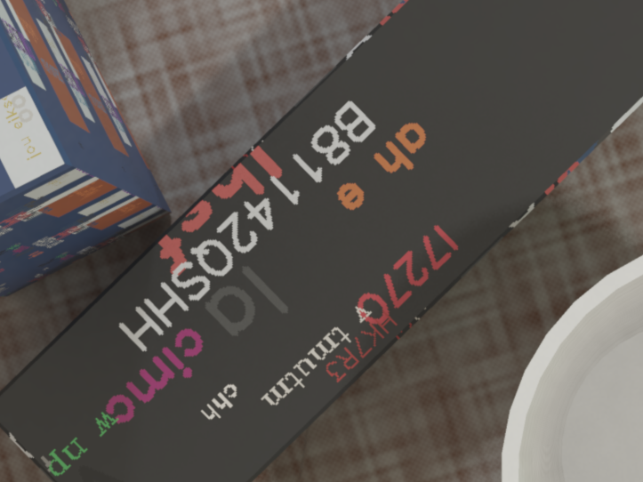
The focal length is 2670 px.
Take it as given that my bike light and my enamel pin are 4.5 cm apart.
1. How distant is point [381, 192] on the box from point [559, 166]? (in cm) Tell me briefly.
3.5 cm or so.
